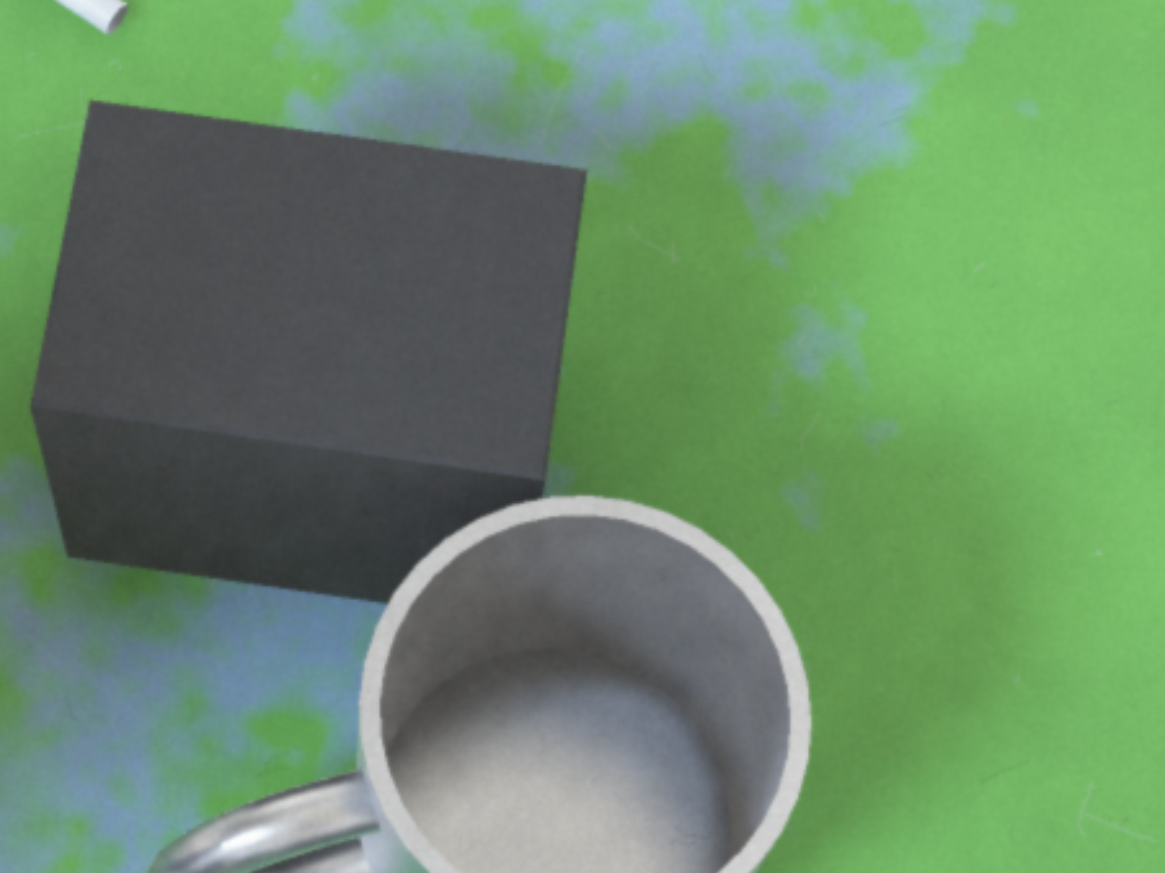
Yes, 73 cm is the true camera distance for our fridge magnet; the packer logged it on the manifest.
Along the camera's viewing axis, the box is 51.6 cm out.
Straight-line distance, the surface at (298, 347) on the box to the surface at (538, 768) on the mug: 10.2 cm.
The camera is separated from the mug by 57.4 cm.
